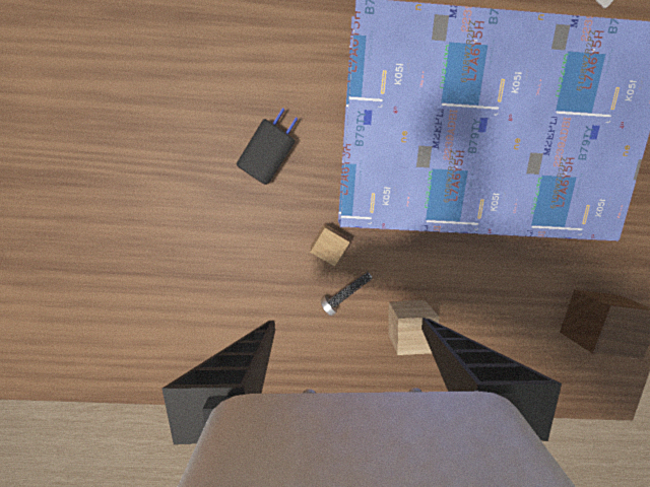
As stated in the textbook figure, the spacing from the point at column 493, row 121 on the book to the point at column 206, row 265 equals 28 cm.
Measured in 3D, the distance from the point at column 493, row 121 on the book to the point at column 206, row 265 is 28 cm.
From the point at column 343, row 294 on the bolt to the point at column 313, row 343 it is 7 cm.
